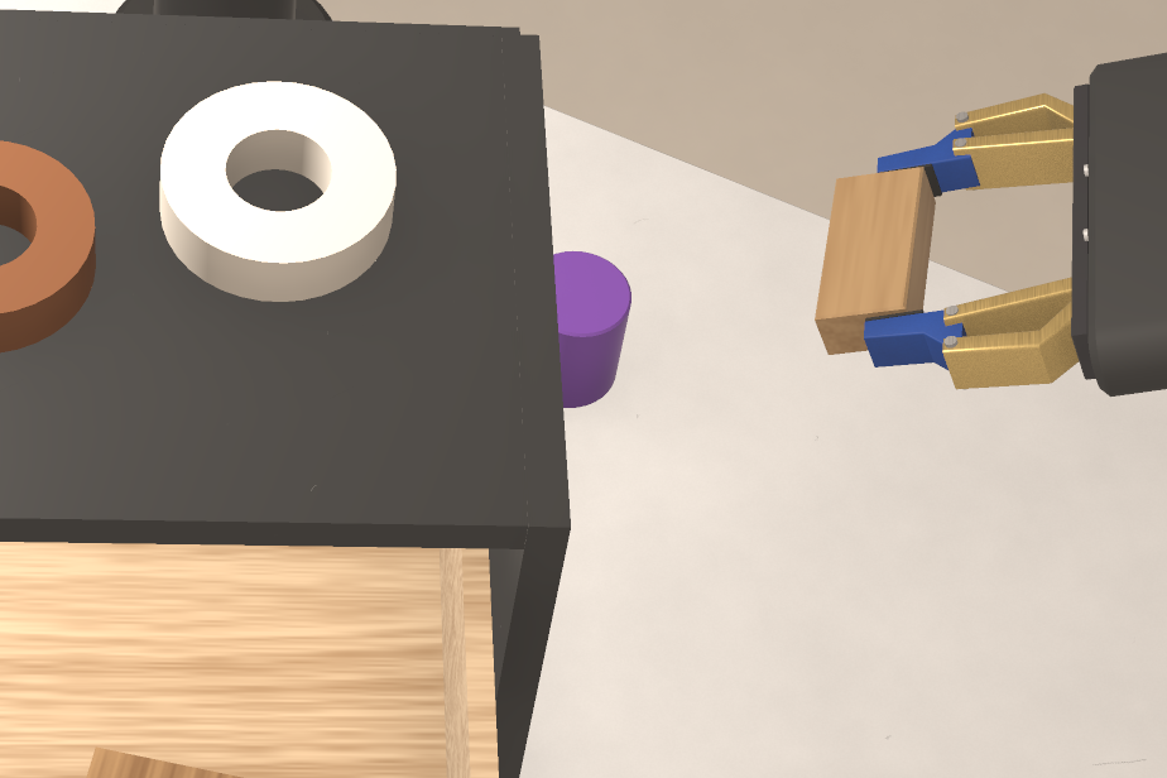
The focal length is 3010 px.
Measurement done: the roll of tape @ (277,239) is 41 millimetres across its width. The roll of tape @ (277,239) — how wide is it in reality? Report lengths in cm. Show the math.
Actual span ~ 4.1 cm (your figure)
So the width is 4.1 cm.
